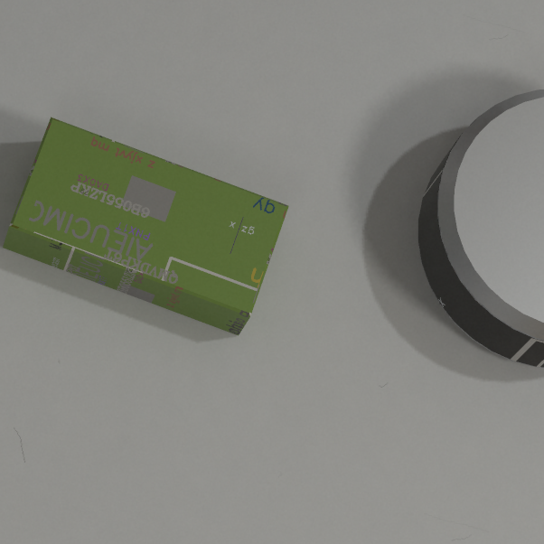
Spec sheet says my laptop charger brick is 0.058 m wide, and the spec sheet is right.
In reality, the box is 0.044 m wide.
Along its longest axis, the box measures 0.079 m.
